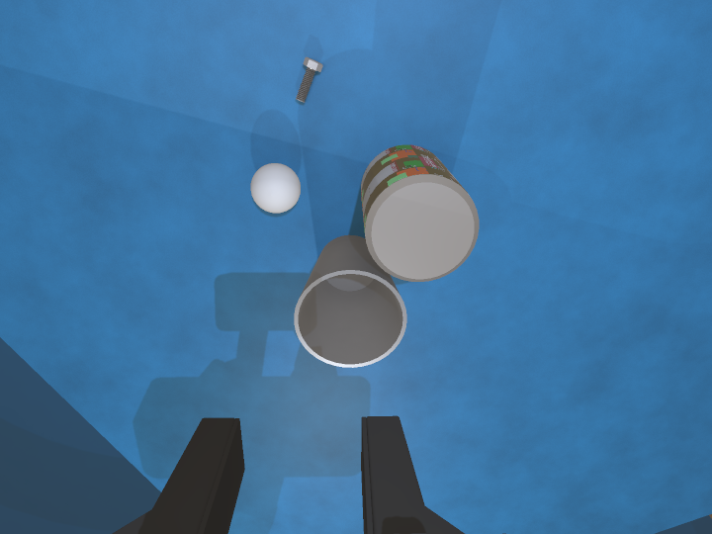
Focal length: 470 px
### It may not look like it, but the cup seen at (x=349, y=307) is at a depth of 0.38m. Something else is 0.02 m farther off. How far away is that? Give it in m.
That would be 0.4 m.

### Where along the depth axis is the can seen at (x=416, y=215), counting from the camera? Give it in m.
That's 0.27 m.

